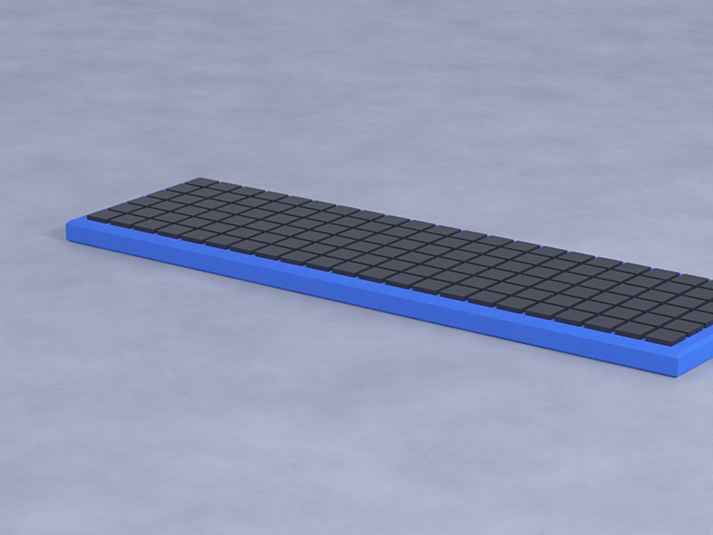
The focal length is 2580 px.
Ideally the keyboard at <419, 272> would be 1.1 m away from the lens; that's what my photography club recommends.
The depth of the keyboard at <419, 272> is 1.5 m.
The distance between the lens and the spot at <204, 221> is 1.6 m.
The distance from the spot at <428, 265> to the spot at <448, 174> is 0.3 m.
